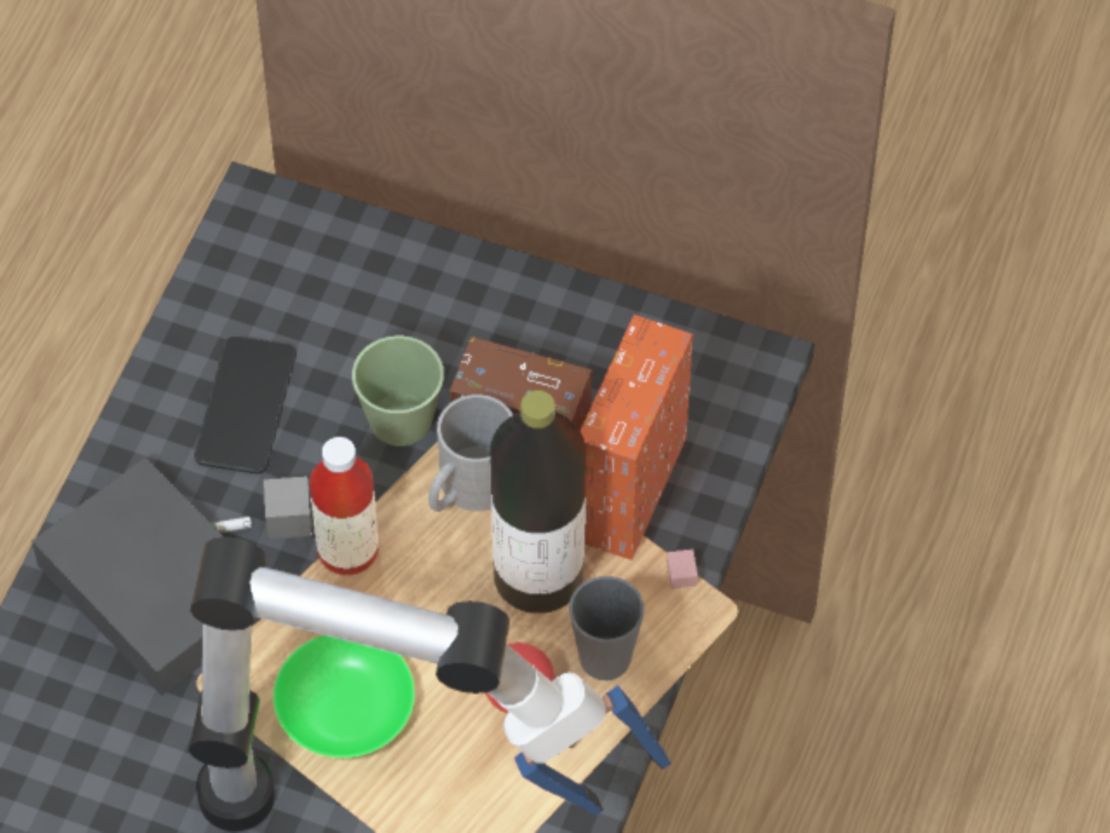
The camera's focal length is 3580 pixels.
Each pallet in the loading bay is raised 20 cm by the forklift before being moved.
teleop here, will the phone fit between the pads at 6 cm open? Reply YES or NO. NO
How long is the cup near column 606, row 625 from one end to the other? about 10 cm
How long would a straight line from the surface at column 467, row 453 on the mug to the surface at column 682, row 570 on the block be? about 25 cm
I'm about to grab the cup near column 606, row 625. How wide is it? about 6 cm
